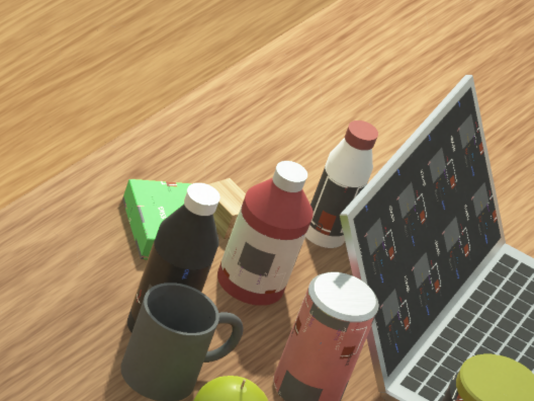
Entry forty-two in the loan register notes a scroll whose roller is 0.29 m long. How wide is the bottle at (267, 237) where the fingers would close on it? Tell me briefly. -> About 0.07 m.
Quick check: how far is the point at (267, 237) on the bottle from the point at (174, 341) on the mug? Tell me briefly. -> Around 0.19 m, point to point.
